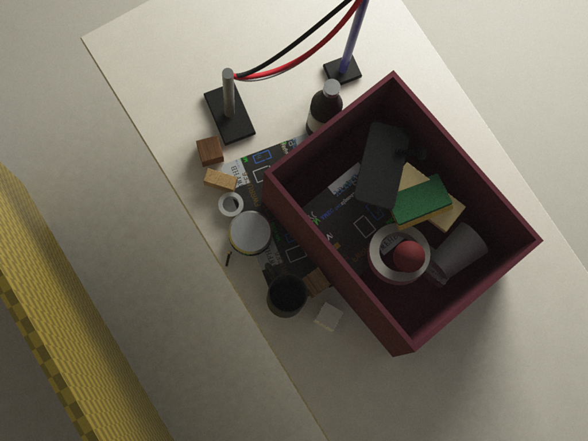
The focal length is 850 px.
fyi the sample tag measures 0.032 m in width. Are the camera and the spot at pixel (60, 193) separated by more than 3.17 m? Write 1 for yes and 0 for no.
0
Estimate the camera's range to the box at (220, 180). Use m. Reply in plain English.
The camera sees the box at (220, 180) at a depth of 1.66 m.
